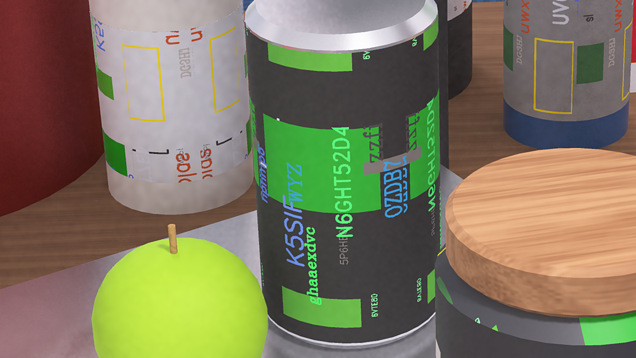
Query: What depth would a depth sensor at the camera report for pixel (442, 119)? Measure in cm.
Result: 77.9
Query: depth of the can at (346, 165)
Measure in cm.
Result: 62.4
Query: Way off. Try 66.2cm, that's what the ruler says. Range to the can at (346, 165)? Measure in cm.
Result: 66.2
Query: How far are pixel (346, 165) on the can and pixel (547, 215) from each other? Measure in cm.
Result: 15.4
